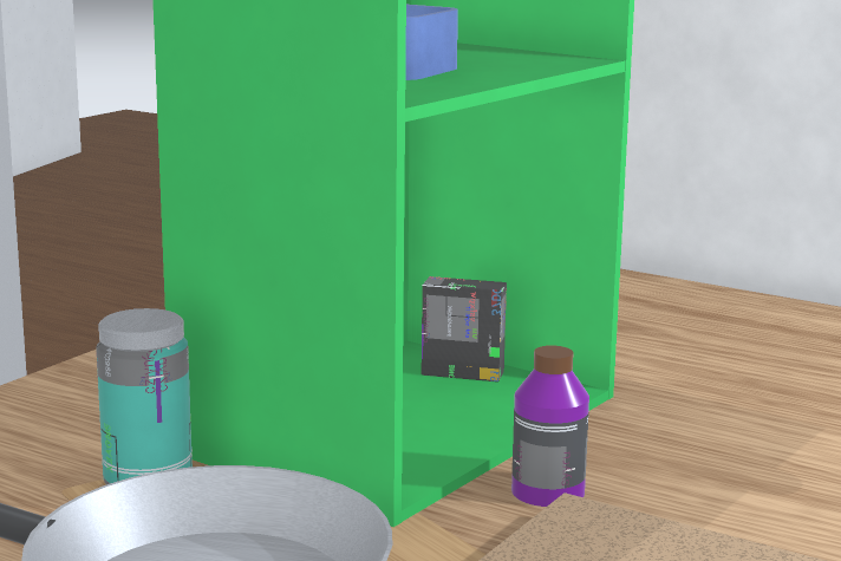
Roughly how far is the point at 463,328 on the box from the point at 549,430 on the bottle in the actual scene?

261mm

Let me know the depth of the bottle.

1103mm

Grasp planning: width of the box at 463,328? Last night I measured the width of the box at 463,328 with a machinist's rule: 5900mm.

I think there's been a mix-up: it looks like 78mm, not 5900mm.

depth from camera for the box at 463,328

1346mm

